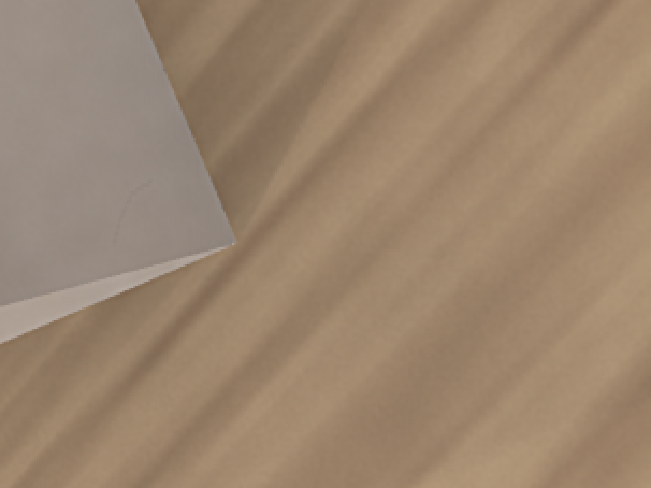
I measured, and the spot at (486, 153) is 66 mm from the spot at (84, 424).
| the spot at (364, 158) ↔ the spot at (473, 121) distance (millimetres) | 15 |
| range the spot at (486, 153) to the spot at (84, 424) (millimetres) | 66 |
